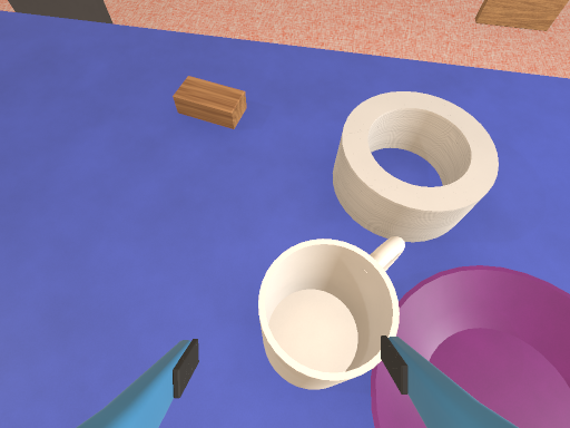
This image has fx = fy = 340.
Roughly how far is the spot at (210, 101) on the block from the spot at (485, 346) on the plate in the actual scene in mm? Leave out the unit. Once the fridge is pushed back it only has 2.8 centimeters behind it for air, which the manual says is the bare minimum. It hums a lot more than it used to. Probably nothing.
285
